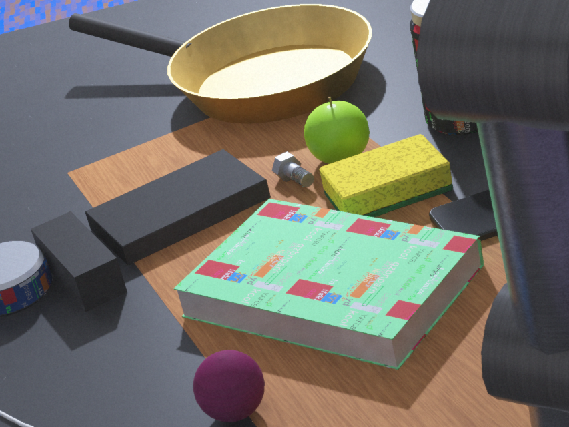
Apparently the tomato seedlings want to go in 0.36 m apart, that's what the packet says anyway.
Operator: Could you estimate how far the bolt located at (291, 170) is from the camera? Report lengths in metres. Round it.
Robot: 1.39
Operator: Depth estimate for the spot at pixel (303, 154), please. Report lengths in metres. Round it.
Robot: 1.45
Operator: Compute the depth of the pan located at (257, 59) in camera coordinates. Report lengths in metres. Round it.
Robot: 1.67
